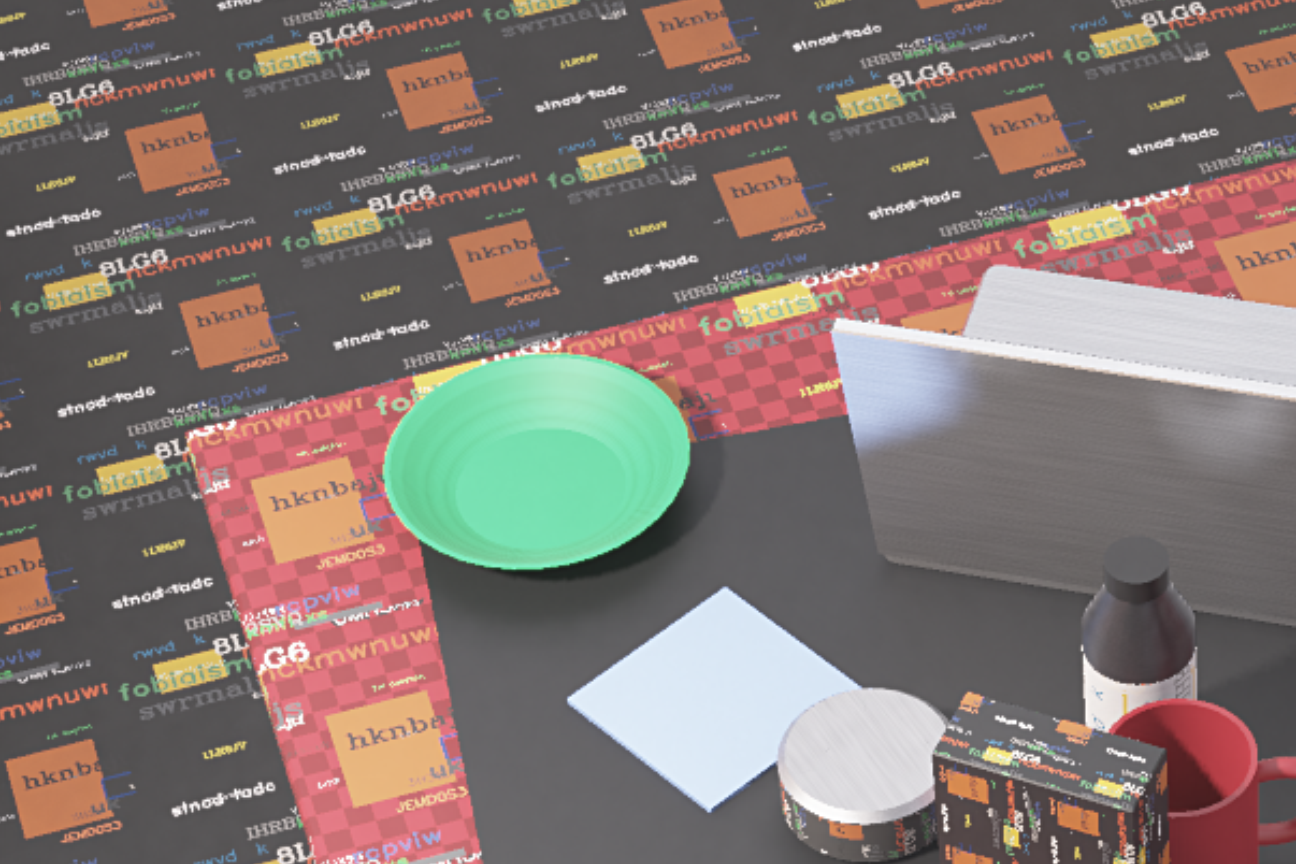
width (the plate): 0.15 m.
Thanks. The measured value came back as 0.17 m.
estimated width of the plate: 0.17 m.
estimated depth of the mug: 2.66 m.
